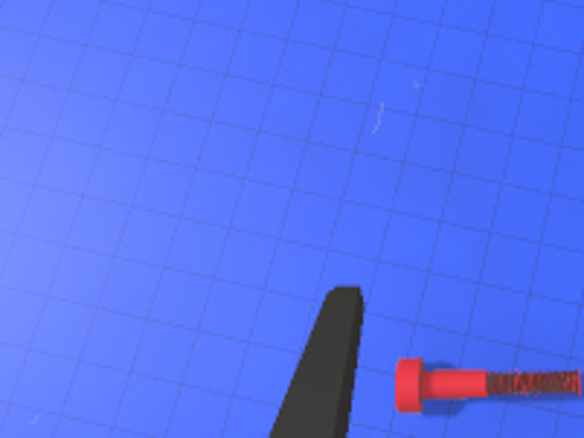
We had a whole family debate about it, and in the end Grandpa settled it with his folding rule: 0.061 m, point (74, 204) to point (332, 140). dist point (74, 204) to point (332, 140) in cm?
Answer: 6.1 cm.
